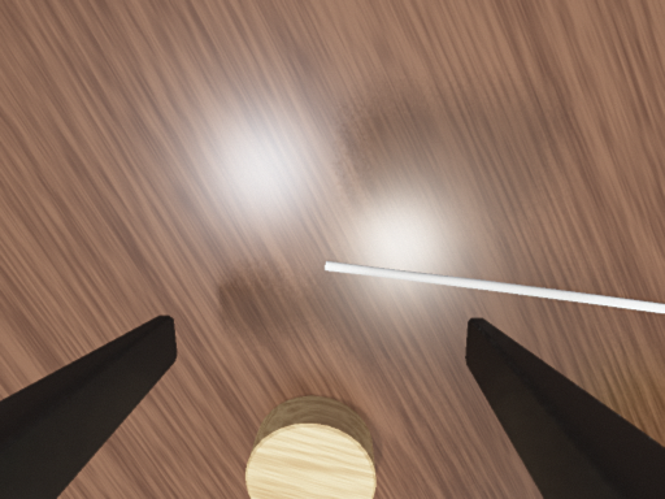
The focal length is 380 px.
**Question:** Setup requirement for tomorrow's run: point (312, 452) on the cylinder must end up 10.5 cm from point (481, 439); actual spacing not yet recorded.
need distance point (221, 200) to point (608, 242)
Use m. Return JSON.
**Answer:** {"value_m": 0.152}

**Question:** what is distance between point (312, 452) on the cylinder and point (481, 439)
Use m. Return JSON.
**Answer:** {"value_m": 0.076}

